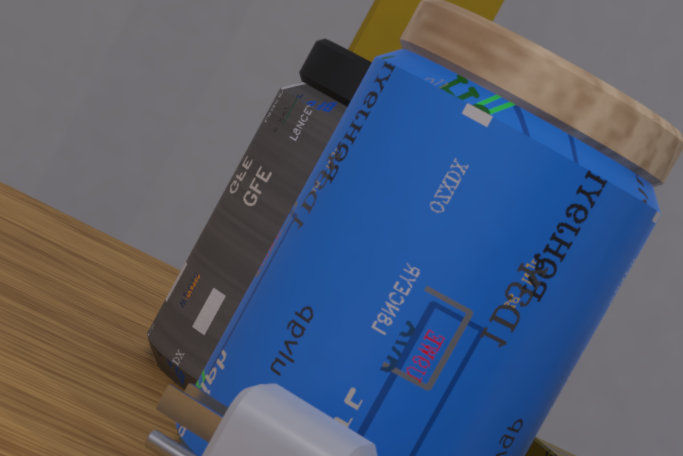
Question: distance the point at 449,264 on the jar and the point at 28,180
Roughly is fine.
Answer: 369 cm

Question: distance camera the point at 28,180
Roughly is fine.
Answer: 400 cm

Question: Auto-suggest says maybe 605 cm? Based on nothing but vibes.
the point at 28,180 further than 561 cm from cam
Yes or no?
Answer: no

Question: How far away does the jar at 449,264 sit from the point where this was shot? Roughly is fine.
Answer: 40 cm

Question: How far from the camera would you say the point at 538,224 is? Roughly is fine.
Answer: 40 cm

